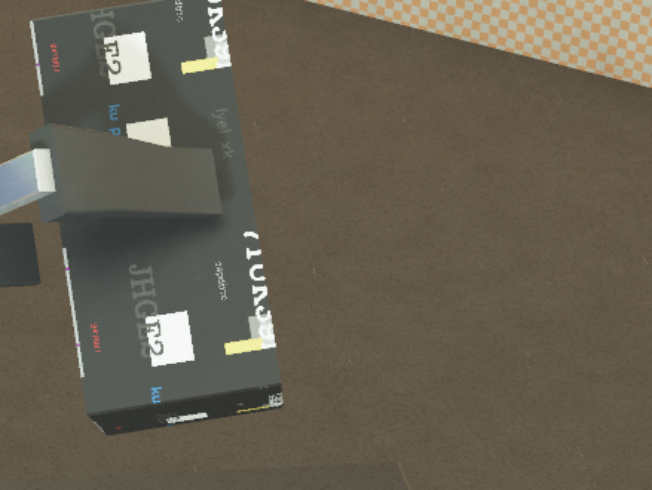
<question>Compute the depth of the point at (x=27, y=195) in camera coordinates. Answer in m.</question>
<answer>0.704</answer>
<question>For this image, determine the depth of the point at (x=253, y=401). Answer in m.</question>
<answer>0.798</answer>
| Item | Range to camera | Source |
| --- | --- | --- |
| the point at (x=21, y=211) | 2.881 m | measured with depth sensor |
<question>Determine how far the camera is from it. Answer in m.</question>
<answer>2.881</answer>
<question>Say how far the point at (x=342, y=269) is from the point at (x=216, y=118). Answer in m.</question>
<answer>2.036</answer>
